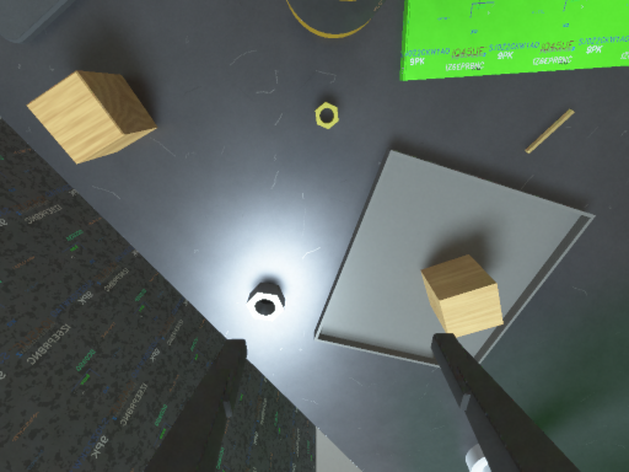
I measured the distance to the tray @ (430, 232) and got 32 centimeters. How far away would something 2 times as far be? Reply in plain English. Going by the figure you gave, it's 64 centimeters.
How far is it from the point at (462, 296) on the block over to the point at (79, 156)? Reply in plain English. Measured in 3D, the distance from the point at (462, 296) on the block to the point at (79, 156) is 36 centimeters.
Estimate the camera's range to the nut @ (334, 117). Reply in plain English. Along the camera's viewing axis, the nut @ (334, 117) is 26.1 centimeters out.
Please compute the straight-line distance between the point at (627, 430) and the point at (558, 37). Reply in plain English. The straight-line distance between the point at (627, 430) and the point at (558, 37) is 64.6 centimeters.
